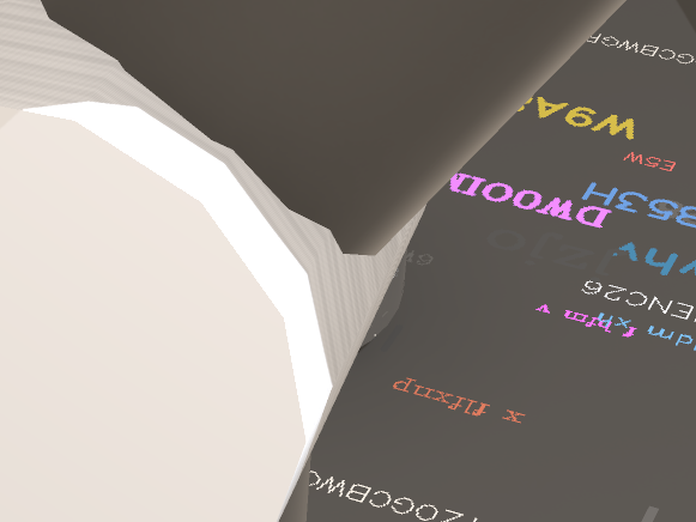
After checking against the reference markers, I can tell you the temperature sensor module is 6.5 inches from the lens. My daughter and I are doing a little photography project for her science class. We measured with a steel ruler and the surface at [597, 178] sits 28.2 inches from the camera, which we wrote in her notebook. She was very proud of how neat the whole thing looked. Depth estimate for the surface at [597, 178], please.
28.2 inches, as you mentioned.
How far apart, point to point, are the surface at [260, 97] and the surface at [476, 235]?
Straight line: 13.5 inches.
